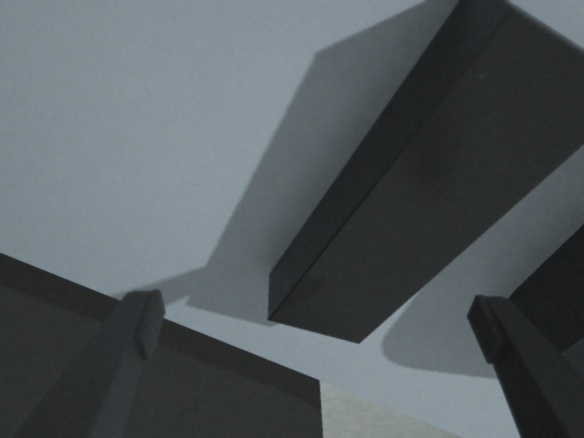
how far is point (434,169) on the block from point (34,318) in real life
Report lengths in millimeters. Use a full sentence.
The direct distance between point (434,169) on the block and point (34,318) works out to 432 mm.
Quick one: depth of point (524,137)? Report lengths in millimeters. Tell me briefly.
The distance from the camera to point (524,137) is 110 mm.
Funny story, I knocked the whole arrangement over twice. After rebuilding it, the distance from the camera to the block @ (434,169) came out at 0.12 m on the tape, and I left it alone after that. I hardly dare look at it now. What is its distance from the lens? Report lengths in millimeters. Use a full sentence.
The z-distance from the camera to the block @ (434,169) is 120 mm.
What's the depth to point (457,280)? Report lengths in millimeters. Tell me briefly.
The z-distance from the camera to point (457,280) is 197 mm.
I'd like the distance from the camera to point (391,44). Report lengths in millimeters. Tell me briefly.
Point (391,44) sits 121 mm from the camera.
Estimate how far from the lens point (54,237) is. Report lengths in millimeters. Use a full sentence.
Relative to the camera, point (54,237) sits at a depth of 174 mm.
